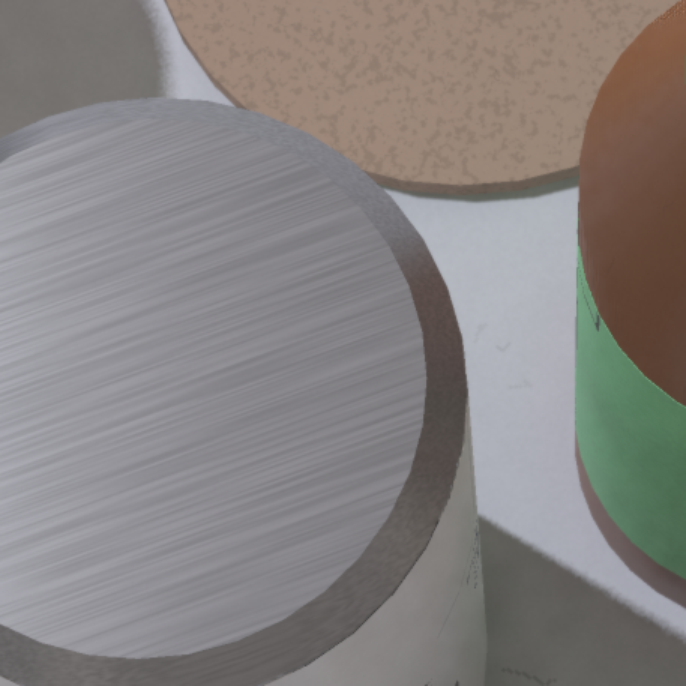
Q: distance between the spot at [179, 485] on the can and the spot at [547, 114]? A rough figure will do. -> 15 cm
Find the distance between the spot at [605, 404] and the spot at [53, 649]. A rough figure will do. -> 10 cm
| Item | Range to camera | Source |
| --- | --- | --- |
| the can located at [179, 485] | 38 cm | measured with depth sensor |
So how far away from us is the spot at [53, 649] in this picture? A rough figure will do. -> 38 cm
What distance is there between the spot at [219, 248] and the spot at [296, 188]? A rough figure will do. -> 1 cm
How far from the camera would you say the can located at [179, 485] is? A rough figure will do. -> 38 cm
